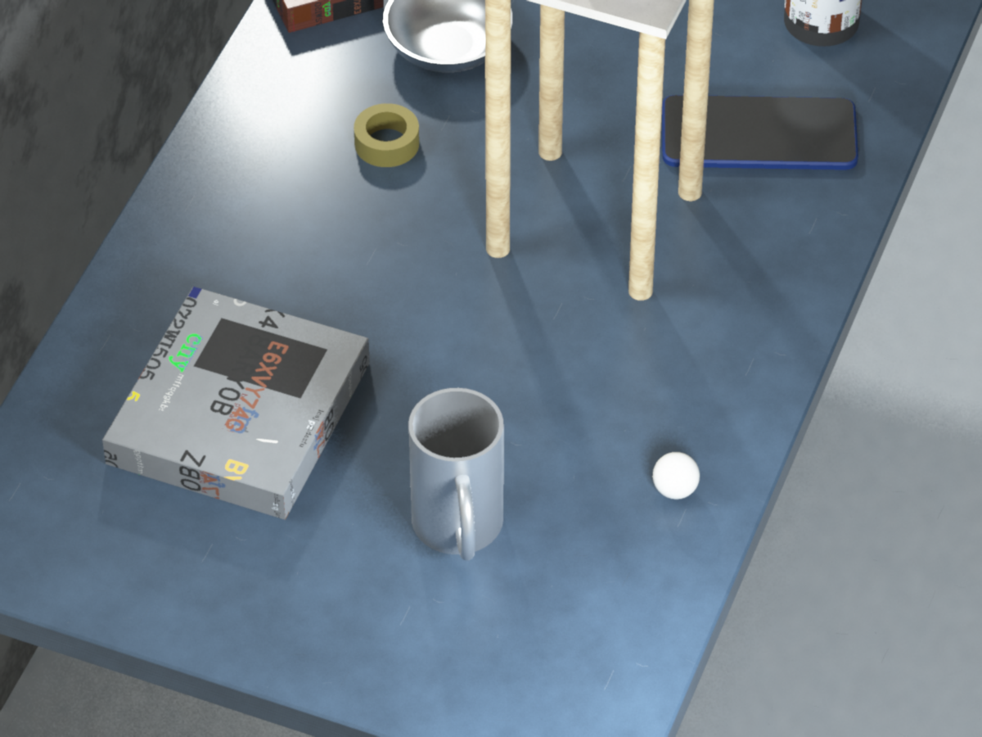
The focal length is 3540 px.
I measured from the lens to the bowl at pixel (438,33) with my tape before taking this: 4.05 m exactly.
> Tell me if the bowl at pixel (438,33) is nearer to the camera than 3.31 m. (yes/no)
No.
